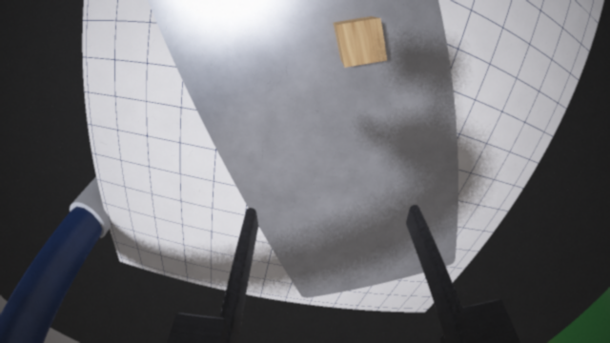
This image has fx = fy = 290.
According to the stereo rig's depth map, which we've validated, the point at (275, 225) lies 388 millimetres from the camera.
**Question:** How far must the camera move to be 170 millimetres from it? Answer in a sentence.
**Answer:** Going by the figure you gave, it's 218 millimetres.

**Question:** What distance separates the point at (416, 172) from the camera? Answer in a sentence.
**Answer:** It's 339 millimetres away.

